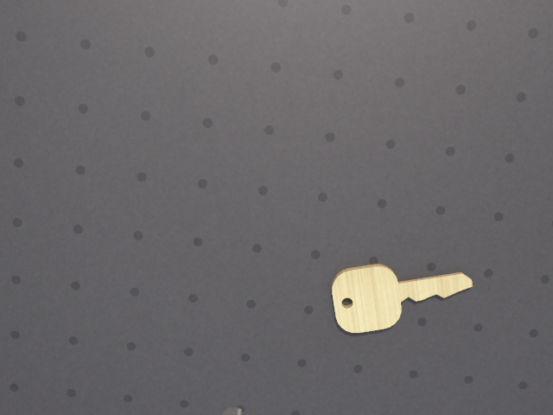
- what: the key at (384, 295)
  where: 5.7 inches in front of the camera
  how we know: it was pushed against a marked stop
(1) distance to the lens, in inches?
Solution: 5.7 inches.
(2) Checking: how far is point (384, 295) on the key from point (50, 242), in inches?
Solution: 3.3 inches.
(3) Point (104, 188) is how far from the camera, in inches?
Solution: 5.7 inches.
